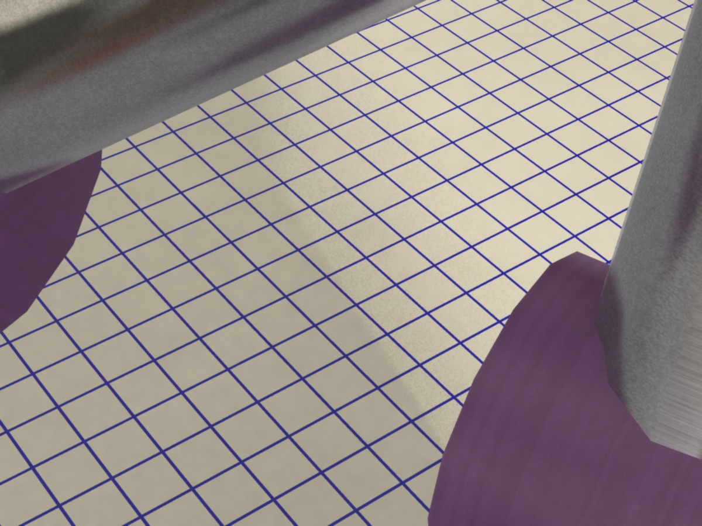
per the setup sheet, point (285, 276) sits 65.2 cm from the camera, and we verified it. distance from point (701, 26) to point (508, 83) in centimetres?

In the real scene, point (701, 26) and point (508, 83) are separated by 51.8 cm, point to point.

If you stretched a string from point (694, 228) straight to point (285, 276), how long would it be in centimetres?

The distance from point (694, 228) to point (285, 276) is 39.6 cm.

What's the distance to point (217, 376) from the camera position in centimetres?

The depth of point (217, 376) is 60.1 cm.

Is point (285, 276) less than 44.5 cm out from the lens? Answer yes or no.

no

